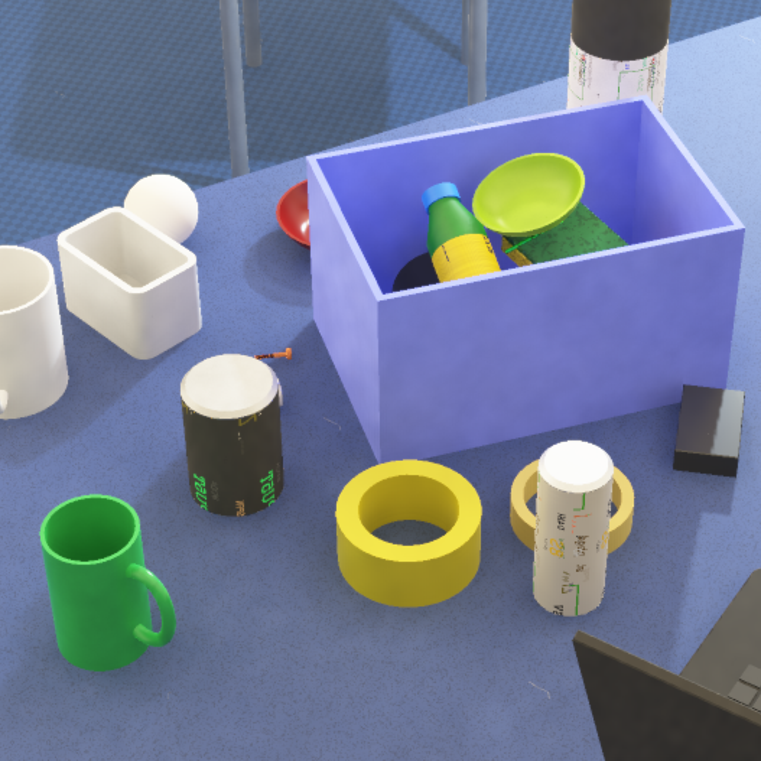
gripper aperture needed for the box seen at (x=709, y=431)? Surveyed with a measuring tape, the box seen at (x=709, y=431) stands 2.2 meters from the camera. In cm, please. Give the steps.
Distance from the camera ≈ 220.0 cm (your figure)
Opposite edges: (677, 427), (740, 434)
Span in the image = √((740 - 677)² + (434 - 427)²) = 63 px
Focal length ≈ 2080 px
Real span = distance from the camera · span in the image / focal length = 220.0 · 63 / 2080 = 6.7 cm
